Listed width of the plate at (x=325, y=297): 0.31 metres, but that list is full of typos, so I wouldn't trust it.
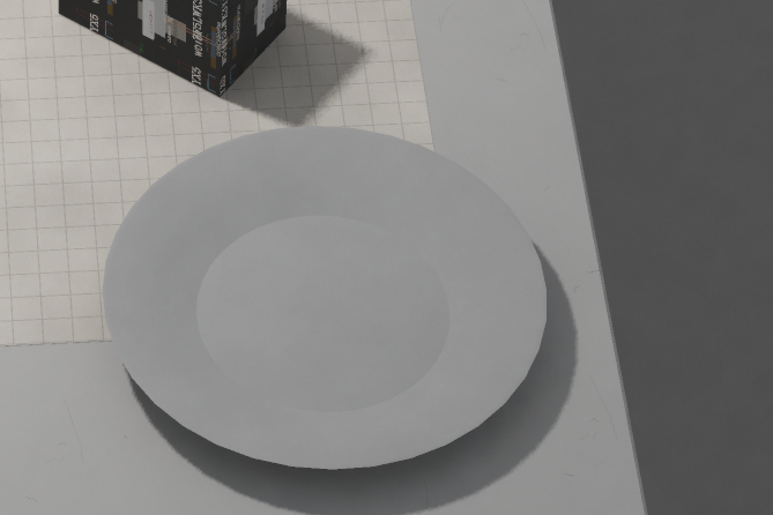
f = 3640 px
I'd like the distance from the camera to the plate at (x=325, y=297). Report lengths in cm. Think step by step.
Real span ≈ 23.7 cm
Opposite edges: (103, 297), (545, 297)
Span in pixels = 545 − 103 = 442 px
Distance from the camera = focal length × real span / span in pixels = 3640 × 23.7 / 442 = 195.2 cm
